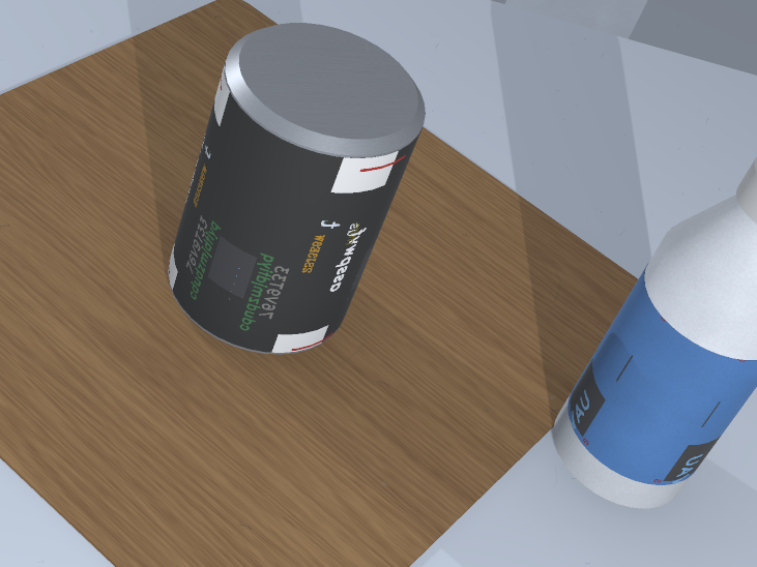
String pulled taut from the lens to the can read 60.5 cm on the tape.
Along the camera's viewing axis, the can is 60.5 cm out.
